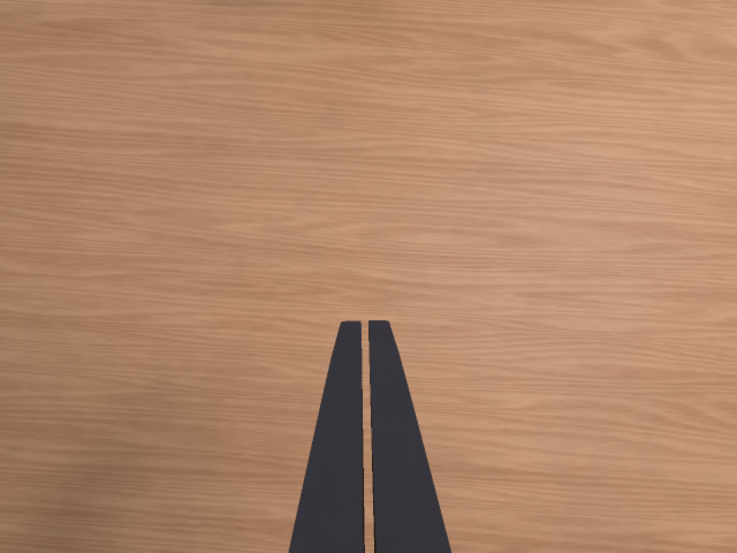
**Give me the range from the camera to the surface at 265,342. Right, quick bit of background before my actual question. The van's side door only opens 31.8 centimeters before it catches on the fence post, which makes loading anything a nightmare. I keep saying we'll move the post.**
23.8 centimeters.

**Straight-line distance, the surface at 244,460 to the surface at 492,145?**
22.3 centimeters.

